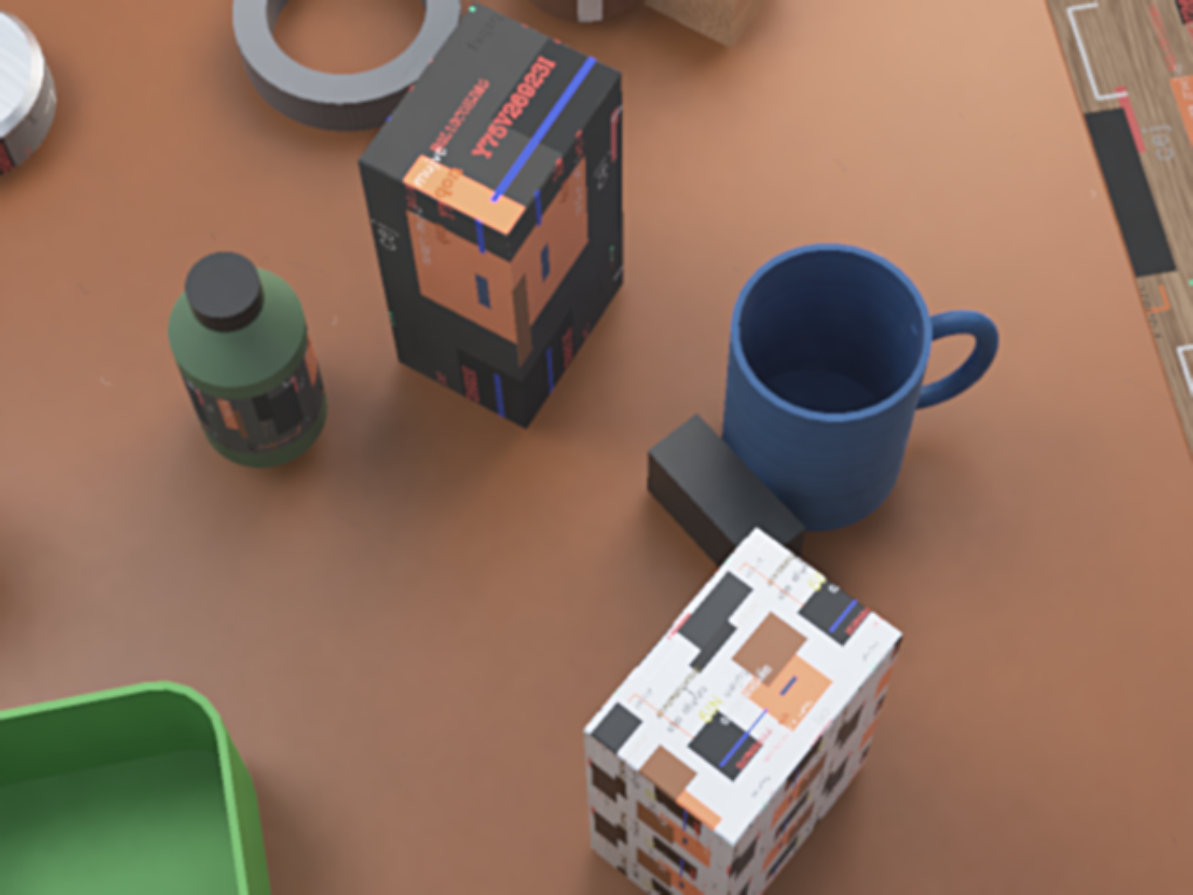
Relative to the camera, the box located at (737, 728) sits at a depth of 0.793 meters.
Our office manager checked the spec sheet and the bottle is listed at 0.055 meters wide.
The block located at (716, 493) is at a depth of 0.961 meters.
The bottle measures 0.055 meters across.
